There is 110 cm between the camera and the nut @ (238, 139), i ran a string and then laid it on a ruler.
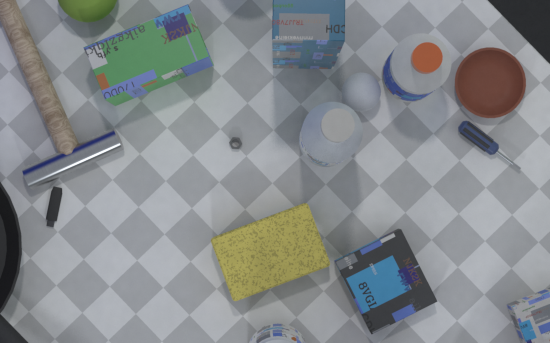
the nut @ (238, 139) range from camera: 110 cm
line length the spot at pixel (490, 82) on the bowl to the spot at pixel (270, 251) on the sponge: 29.4 cm
